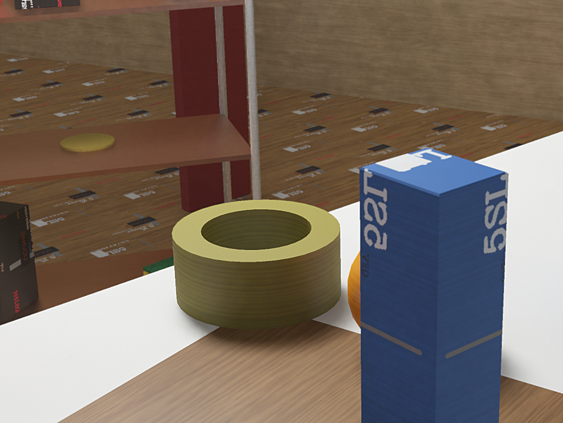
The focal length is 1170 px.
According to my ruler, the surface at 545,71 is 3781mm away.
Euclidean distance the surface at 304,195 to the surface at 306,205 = 2325mm
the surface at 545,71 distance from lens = 3781mm
